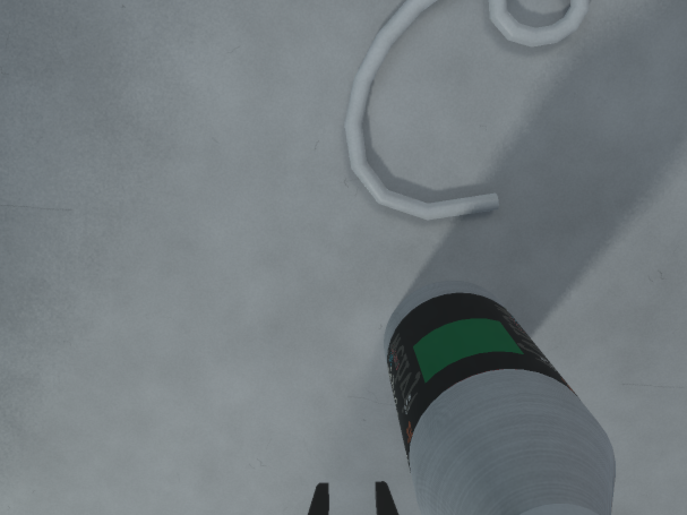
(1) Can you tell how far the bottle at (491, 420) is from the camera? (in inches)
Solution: Looks like 5.8 inches.
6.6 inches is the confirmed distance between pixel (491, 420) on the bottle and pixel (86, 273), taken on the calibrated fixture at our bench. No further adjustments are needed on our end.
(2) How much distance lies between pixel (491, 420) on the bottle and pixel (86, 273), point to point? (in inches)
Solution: Straight line: 6.6 inches.
